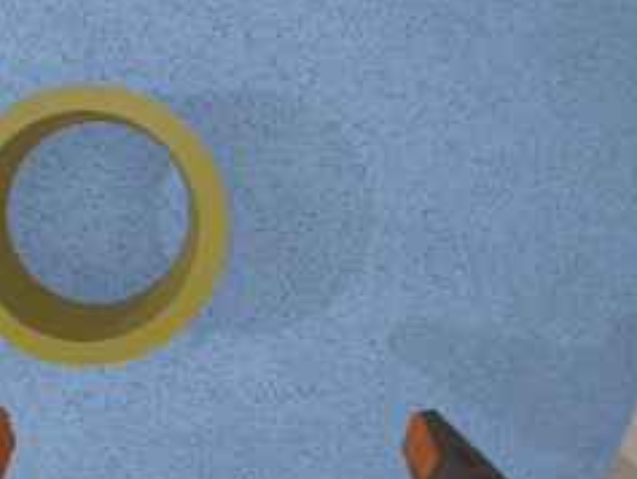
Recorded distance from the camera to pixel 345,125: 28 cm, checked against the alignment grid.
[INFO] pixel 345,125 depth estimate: 28 cm
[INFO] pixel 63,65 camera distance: 22.9 cm
